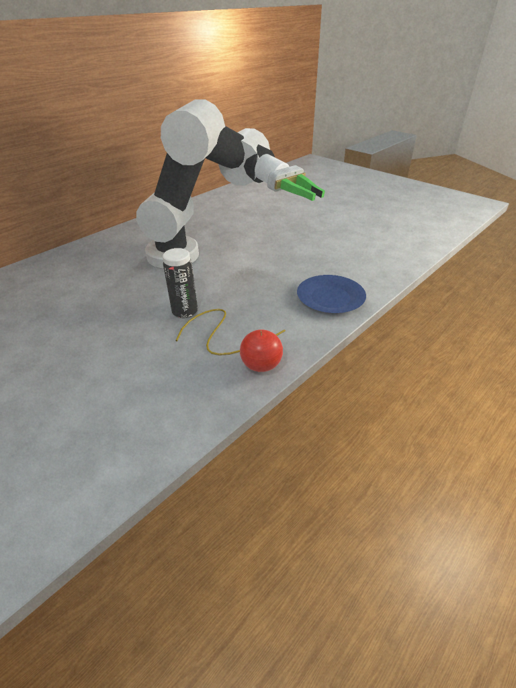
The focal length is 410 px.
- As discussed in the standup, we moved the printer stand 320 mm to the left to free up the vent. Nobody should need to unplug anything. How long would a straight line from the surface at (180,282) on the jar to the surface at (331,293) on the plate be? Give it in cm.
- I get 36.7 centimeters.
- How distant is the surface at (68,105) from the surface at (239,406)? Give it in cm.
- Estimated: 92.6 centimeters.
